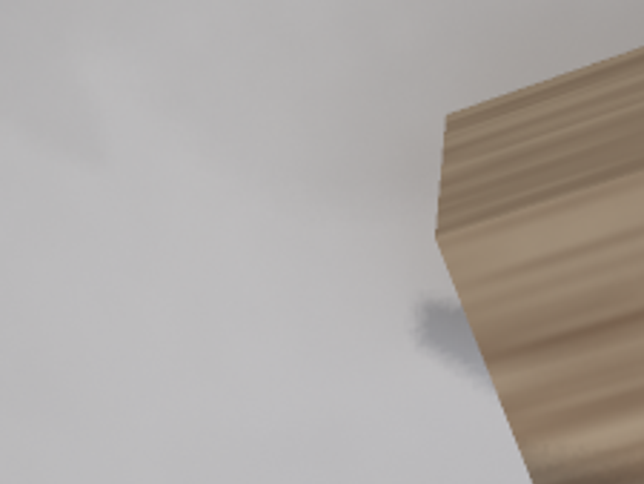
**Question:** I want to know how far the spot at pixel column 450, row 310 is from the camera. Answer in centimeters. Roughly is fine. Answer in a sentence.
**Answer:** Along the camera's viewing axis, the spot at pixel column 450, row 310 is 19 centimeters out.

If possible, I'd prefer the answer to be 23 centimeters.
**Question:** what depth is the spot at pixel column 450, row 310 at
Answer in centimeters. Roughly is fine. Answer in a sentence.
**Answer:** The camera sees the spot at pixel column 450, row 310 at a depth of 19 centimeters.

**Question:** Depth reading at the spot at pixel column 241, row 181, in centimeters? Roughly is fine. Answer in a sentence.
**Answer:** The camera sees the spot at pixel column 241, row 181 at a depth of 19 centimeters.

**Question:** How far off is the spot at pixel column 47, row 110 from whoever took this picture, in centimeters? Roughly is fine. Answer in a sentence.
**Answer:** The spot at pixel column 47, row 110 sits 19 centimeters from the camera.

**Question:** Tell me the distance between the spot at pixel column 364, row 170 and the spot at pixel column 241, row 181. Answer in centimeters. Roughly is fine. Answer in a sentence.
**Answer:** The distance from the spot at pixel column 364, row 170 to the spot at pixel column 241, row 181 is 2 centimeters.

